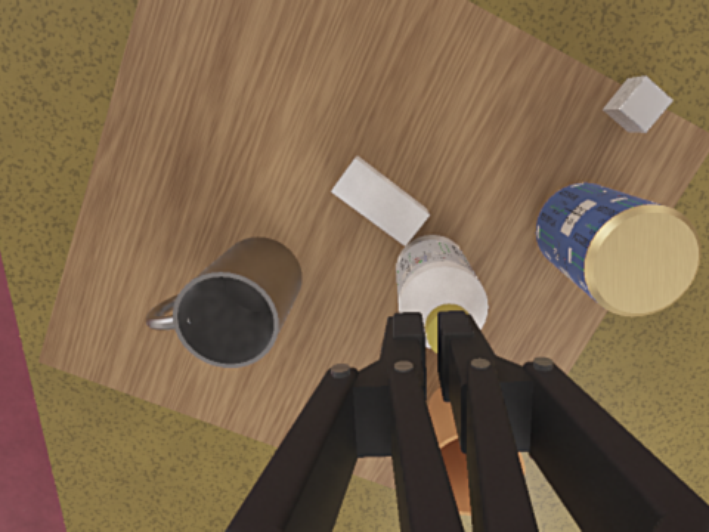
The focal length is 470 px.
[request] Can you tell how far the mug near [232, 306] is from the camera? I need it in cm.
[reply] 40.9 cm
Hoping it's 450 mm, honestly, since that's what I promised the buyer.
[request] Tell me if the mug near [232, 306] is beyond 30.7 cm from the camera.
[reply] Yes
